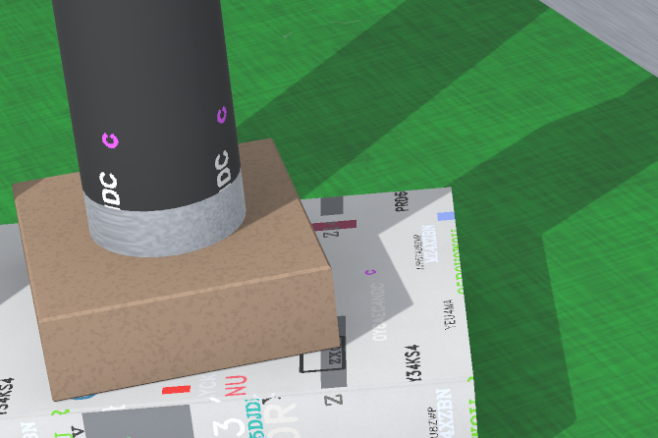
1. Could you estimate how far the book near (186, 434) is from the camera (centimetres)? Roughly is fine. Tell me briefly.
The book near (186, 434) has a depth from the camera of 62 cm.
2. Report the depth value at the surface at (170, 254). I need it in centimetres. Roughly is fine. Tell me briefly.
The depth of the surface at (170, 254) is 63 cm.
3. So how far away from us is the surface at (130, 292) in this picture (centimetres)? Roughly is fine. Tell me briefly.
The distance between the lens and the surface at (130, 292) is 61 cm.
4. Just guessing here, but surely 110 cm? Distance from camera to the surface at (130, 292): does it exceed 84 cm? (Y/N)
N.
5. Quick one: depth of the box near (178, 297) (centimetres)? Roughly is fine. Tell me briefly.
The camera is separated from the box near (178, 297) by 61 cm.
